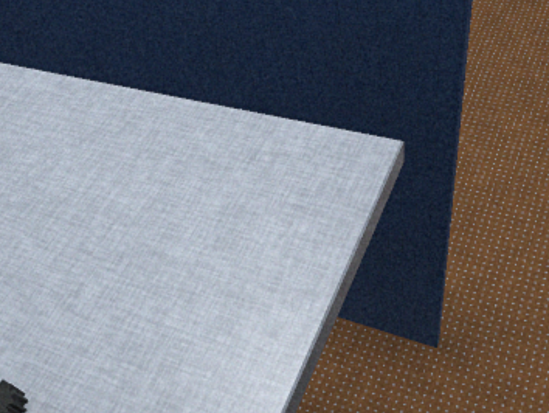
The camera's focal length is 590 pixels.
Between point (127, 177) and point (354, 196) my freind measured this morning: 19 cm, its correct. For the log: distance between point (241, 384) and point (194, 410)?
From point (241, 384) to point (194, 410) it is 3.3 cm.

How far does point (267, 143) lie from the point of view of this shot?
Seen from the camera, point (267, 143) lies at a depth of 49.2 cm.

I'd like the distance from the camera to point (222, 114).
Point (222, 114) is at a depth of 52.4 cm.

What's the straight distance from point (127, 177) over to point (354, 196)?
Point (127, 177) and point (354, 196) are 19 cm apart.

